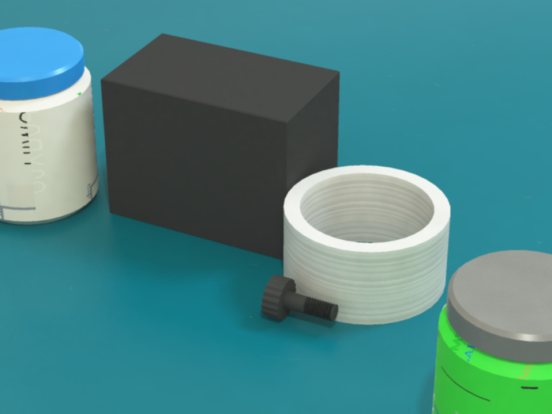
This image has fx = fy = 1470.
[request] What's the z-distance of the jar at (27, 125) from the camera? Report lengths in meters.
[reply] 0.87 m.
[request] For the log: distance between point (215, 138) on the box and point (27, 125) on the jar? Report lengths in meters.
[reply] 0.11 m.
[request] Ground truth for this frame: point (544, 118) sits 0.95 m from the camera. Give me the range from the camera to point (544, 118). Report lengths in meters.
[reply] 0.95 m.
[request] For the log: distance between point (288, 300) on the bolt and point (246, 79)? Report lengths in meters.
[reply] 0.13 m.
